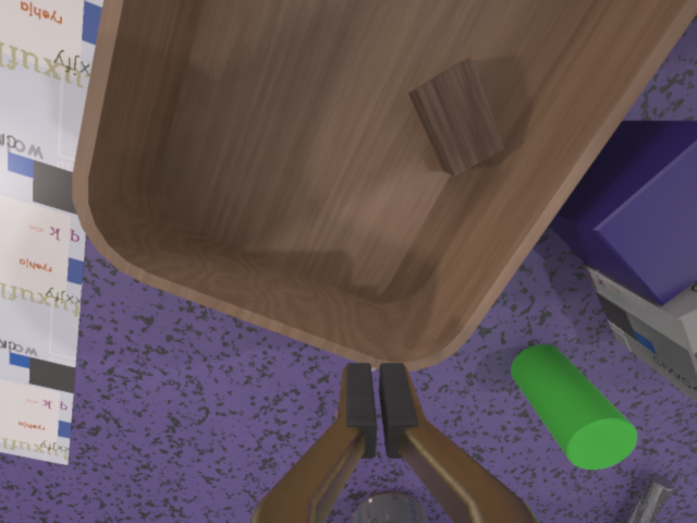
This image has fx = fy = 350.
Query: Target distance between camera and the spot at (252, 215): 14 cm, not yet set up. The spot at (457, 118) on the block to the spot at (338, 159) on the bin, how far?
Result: 5.4 cm.
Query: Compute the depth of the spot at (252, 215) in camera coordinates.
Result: 16.7 cm.
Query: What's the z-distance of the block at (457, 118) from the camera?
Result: 13.8 cm.
